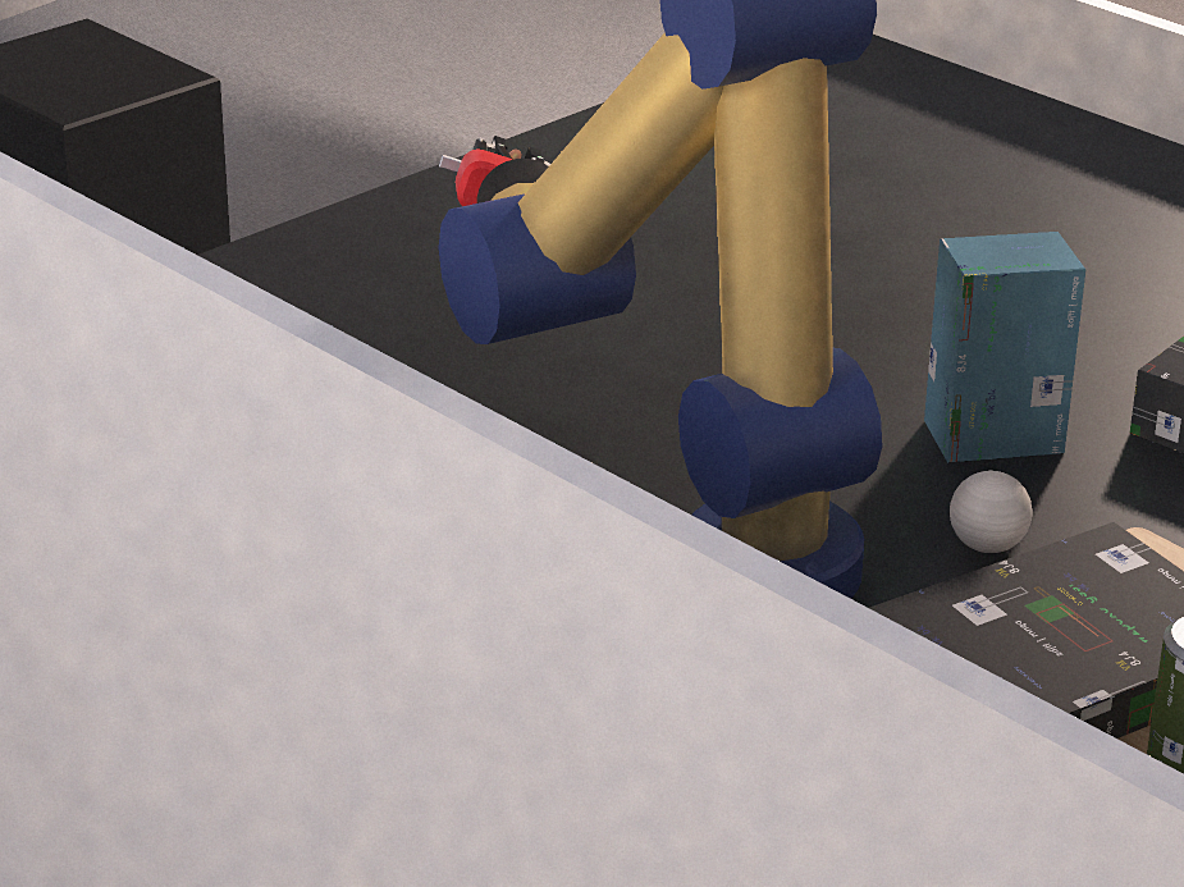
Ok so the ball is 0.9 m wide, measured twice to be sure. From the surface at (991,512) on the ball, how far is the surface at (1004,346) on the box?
0.15 m
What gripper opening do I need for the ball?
I think there's been a mix-up: it looks like 0.06 m, not 0.9 m.
